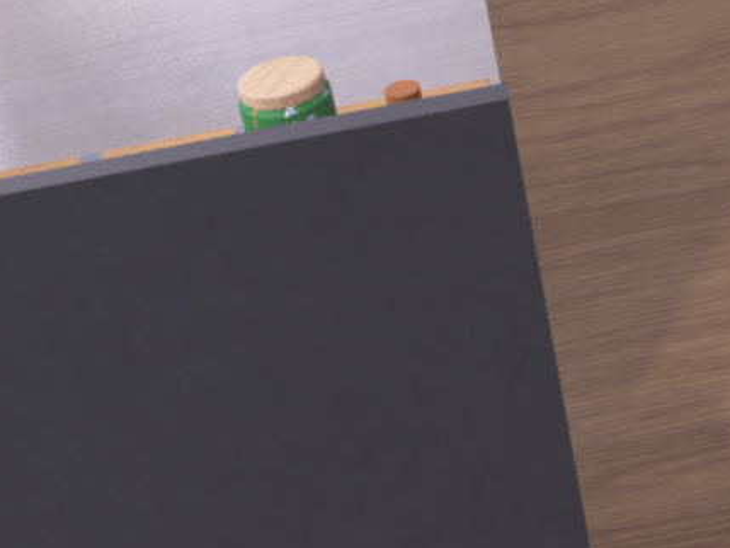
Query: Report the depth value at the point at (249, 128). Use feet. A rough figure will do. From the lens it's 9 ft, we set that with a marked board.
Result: You said it's 9 ft.
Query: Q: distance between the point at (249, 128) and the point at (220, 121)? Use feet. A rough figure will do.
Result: 2 ft
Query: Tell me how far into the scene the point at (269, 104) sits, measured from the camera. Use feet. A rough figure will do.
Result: The depth is 9 ft.
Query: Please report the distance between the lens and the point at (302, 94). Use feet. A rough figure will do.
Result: 9 ft.
